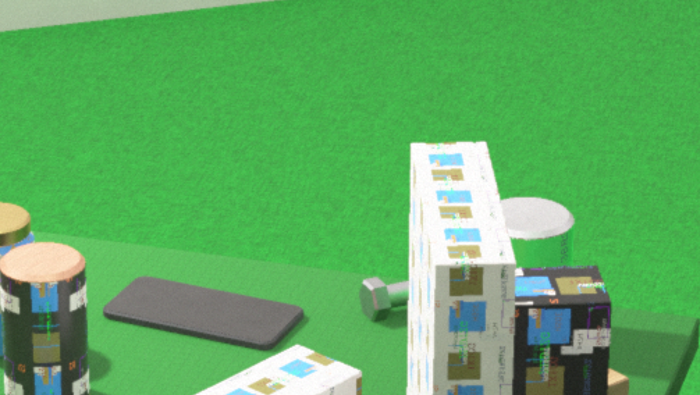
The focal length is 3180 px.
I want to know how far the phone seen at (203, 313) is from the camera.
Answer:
2.6 m
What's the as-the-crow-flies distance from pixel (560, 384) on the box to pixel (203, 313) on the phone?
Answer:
0.41 m
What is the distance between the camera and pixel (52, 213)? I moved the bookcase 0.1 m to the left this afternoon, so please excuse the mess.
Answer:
4.32 m
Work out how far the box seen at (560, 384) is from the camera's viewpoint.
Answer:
2.3 m
